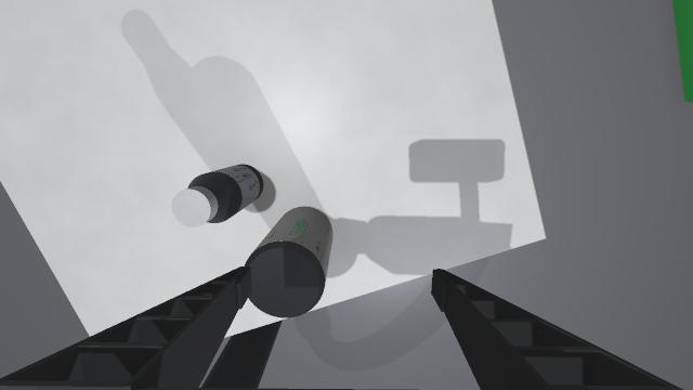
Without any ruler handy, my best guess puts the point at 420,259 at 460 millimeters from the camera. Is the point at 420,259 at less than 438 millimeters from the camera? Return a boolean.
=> True
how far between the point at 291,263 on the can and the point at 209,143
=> 187 millimeters.
